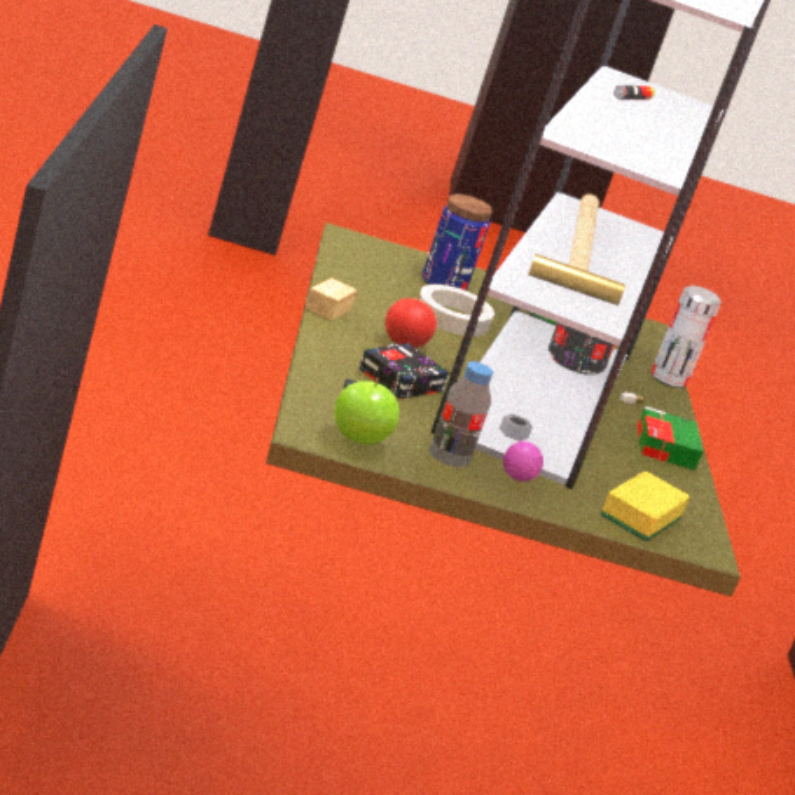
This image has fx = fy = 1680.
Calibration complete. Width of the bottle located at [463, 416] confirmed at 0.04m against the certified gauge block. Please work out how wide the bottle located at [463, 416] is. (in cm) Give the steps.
Actual size ≈ 4.0 cm (your figure)
Answer: 4.0 cm
